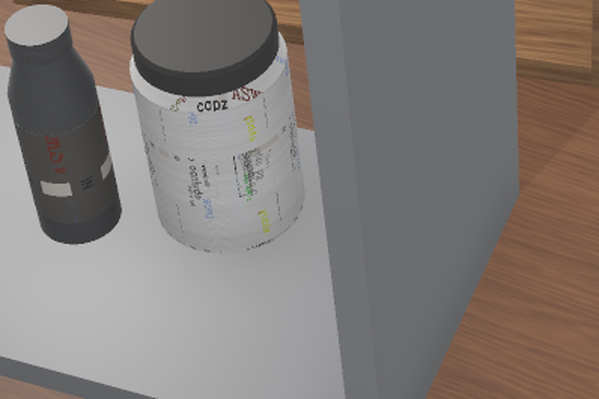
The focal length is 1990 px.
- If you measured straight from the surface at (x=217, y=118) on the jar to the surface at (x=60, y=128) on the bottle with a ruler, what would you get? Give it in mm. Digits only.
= 81
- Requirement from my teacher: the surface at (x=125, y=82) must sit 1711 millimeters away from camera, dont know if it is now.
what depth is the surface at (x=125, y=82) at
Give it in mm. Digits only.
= 1099
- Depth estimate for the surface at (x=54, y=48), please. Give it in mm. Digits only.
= 913
